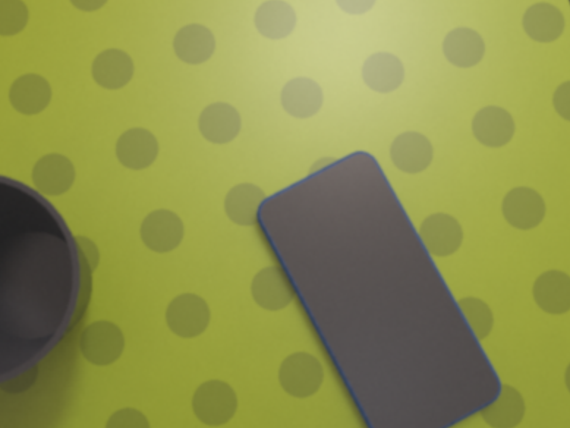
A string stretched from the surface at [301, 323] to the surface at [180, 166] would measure 0.108 m.
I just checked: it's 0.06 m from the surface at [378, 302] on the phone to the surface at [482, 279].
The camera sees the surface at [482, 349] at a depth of 0.354 m.
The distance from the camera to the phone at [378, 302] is 0.353 m.
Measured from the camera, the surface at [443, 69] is 0.381 m away.
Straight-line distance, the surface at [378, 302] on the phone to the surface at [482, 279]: 0.06 m.
